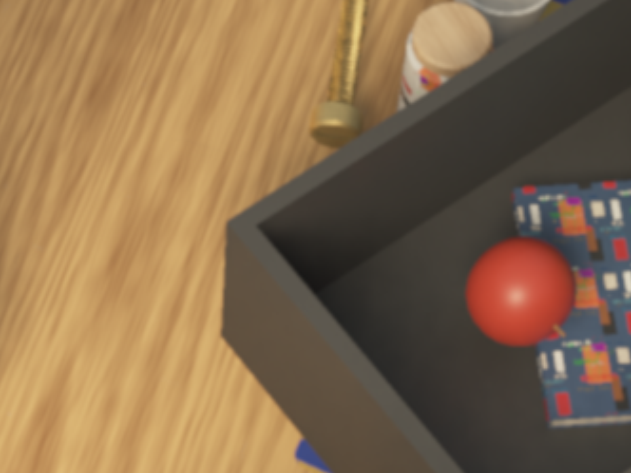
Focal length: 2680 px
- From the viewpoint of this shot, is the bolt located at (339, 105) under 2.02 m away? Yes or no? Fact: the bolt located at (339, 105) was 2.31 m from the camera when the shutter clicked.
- no
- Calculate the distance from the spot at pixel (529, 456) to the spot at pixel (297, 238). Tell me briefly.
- Straight line: 0.27 m.
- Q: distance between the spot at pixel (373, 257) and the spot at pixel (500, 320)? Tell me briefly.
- Straight line: 0.16 m.
